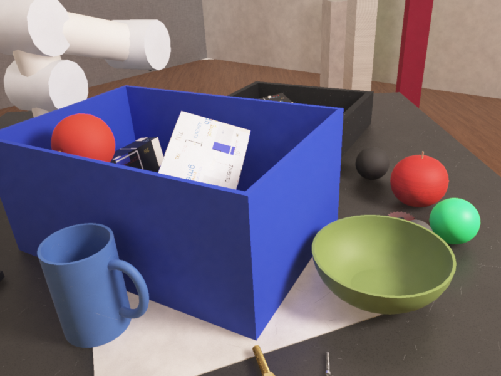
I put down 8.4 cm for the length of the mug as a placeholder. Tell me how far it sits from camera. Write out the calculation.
True size ~ 12.6 cm
Endpoints: (76, 225), (115, 338)
Apparent size = sqrt((115 - 76)**2 + (338 - 225)**2) = 120 px
Focal length ~ 430 px
Distance = focal length * true size / apparent size = 430 * 12.6 / 120 = 45.1 cm
